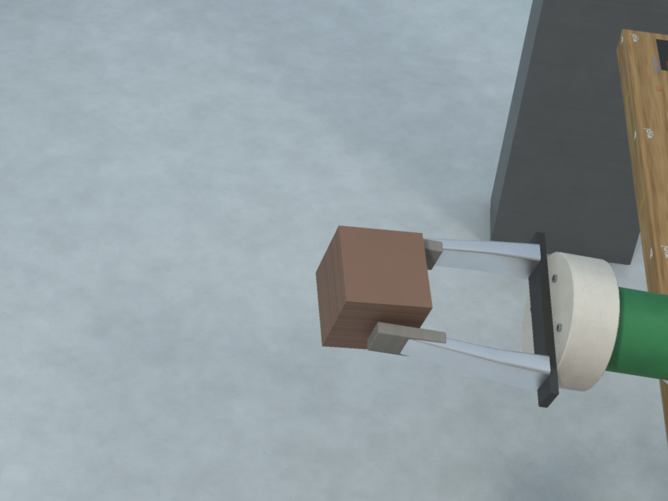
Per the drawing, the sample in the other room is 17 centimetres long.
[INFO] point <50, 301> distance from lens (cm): 230.3
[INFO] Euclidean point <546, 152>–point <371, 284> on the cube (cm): 164.4
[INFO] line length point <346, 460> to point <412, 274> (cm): 131.2
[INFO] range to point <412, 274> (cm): 81.9
